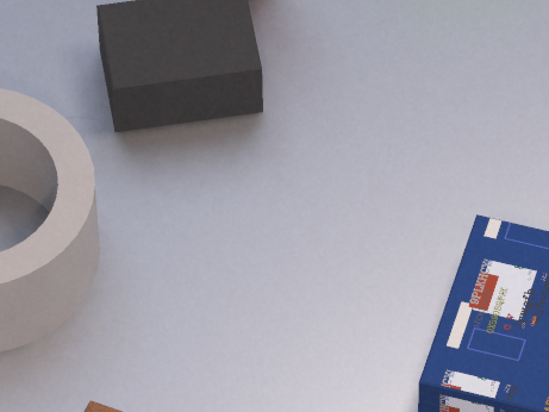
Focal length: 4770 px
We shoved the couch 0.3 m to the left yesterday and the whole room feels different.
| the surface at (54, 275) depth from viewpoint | 1.99 m |
